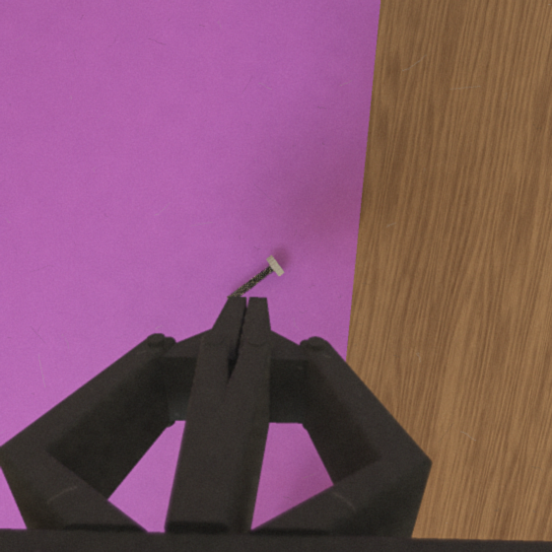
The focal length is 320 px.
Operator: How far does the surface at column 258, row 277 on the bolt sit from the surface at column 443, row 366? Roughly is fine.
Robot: Around 12 centimetres
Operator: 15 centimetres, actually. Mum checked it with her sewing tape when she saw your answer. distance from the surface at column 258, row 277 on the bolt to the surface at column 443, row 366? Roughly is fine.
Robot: 15 centimetres
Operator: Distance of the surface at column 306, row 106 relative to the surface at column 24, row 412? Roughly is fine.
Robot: Around 30 centimetres
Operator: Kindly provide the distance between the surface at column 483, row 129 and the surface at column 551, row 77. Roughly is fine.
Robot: Around 6 centimetres
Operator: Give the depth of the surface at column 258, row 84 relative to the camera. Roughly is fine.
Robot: Around 23 centimetres
